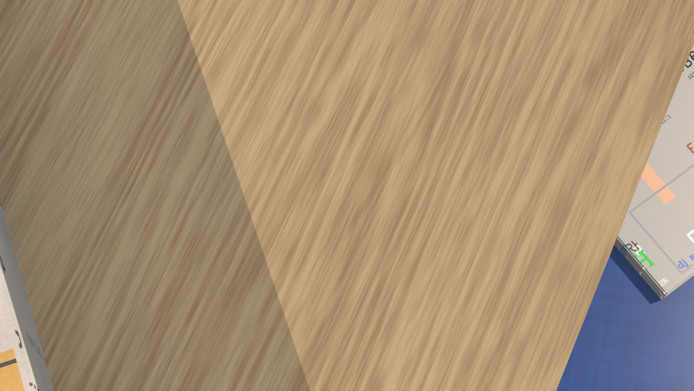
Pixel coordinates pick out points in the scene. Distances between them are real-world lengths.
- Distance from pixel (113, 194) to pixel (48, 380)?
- Straight-line distance, pixel (48, 380) to pixel (113, 194): 57mm.
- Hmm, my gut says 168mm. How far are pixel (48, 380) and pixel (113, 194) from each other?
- Straight-line distance, pixel (48, 380) to pixel (113, 194): 57mm.
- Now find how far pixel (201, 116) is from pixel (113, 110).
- The distance from pixel (113, 110) to pixel (201, 116) is 26mm.
